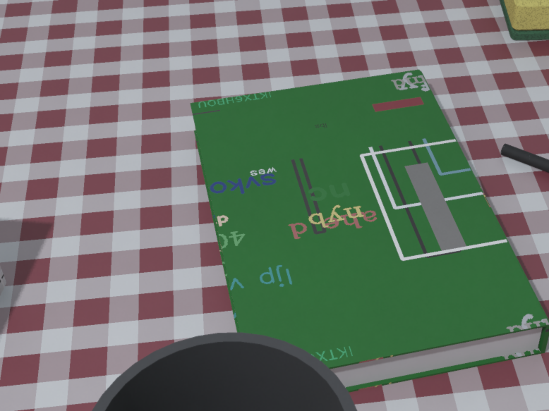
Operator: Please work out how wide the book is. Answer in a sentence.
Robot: I'd estimate 117 mm.
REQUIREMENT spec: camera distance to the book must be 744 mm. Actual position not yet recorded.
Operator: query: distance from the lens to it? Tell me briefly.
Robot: Depth: 409 mm.
